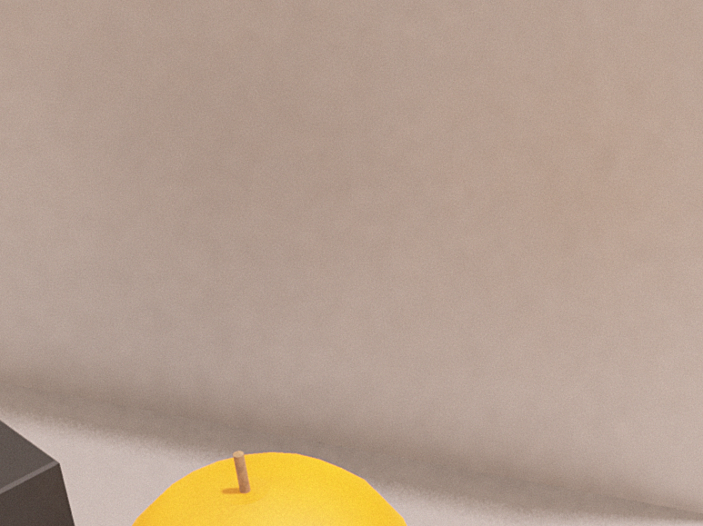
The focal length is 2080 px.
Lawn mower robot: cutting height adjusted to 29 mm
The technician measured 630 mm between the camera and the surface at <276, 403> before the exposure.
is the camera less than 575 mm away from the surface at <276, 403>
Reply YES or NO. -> NO
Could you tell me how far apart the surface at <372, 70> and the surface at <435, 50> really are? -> 21 mm
